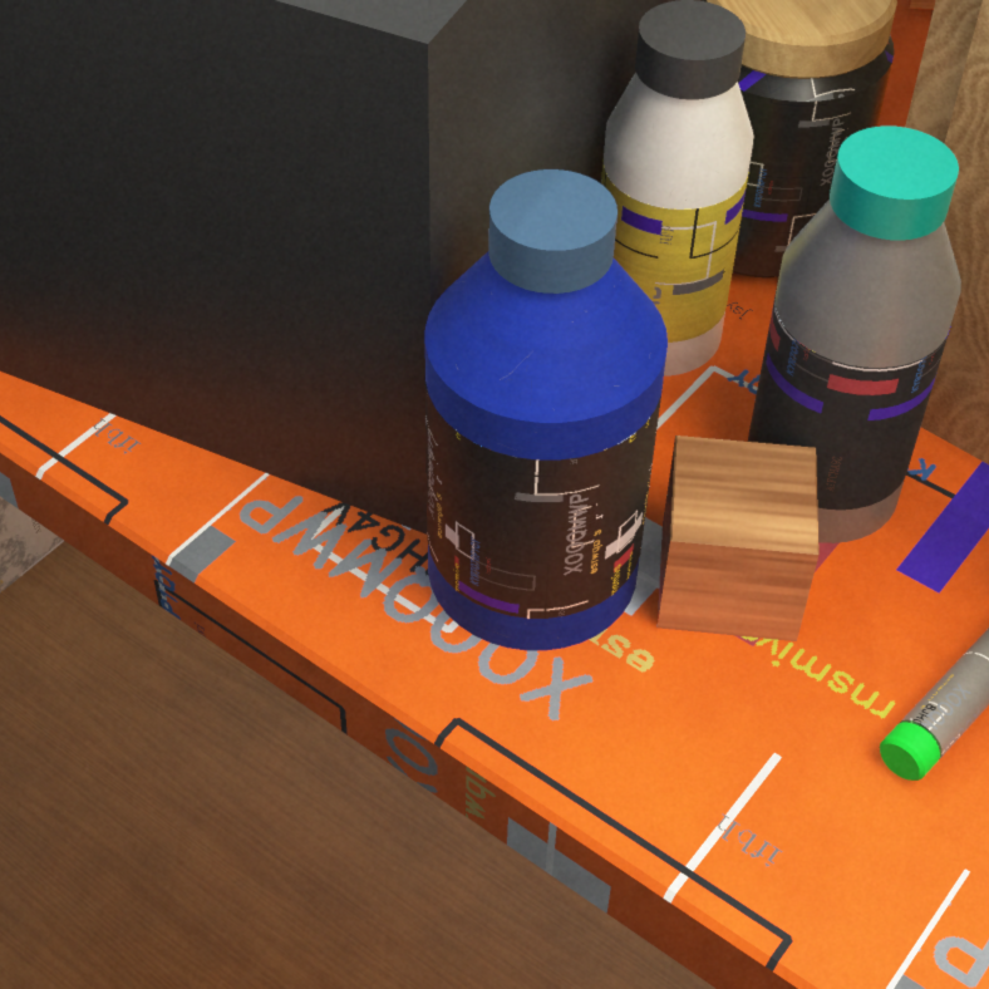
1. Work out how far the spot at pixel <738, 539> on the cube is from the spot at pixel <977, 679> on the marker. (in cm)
about 7.4 cm
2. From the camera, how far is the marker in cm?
about 45.4 cm
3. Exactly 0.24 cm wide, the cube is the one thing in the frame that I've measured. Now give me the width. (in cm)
I think there's been a mix-up: it looks like 4.1 cm, not 0.24 cm.
